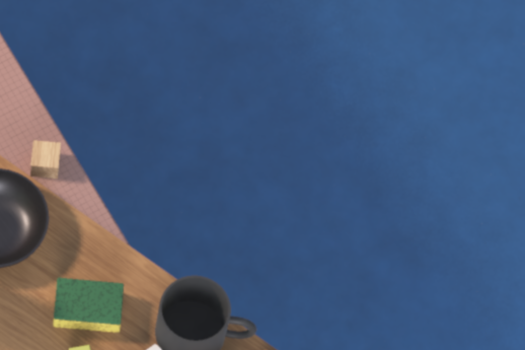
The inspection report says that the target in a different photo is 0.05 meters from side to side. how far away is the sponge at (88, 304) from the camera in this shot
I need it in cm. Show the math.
Actual size ≈ 8.7 cm
Edges: (54, 302), (122, 307)
Size in pixels = sqrt((122 - 54)^2 + (307 - 302)^2) = 68 px
Focal length ≈ 2570 px
Depth = focal length * actual size / size in pixels = 2570 * 8.7 / 68 = 328.8 cm
